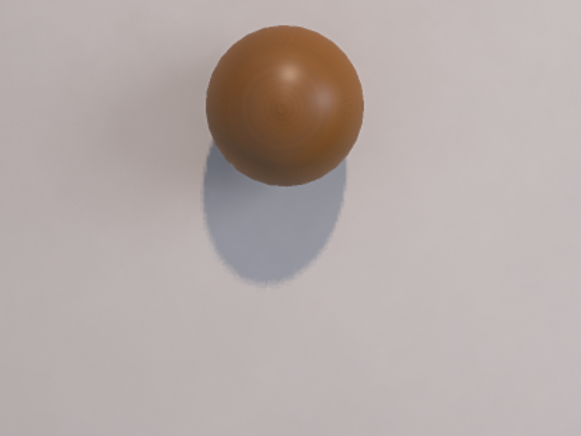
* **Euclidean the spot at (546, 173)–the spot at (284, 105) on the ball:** 3.3 in
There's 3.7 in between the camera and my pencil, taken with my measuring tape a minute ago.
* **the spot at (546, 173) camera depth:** 8.5 in
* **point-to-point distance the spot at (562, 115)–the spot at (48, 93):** 5.6 in
